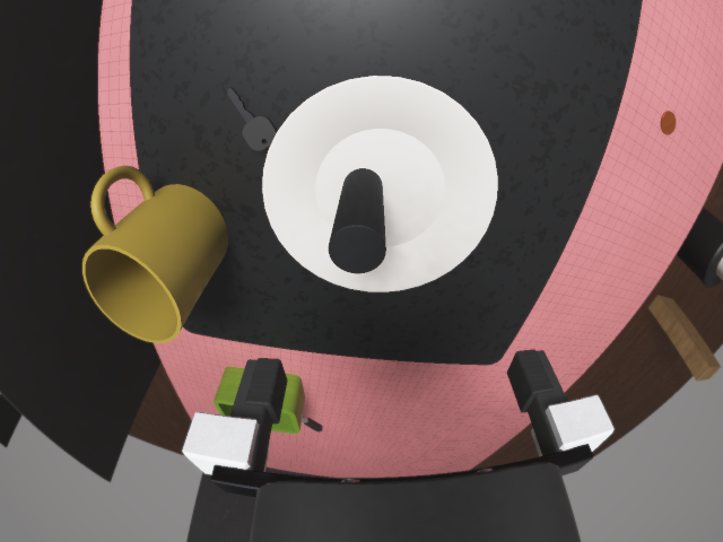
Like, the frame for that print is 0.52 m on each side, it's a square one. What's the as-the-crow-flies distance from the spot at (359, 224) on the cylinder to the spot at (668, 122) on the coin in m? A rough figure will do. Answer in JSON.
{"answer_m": 0.29}
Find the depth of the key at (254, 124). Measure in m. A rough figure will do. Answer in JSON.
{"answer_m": 0.2}
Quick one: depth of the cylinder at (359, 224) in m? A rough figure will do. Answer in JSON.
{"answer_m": 0.15}
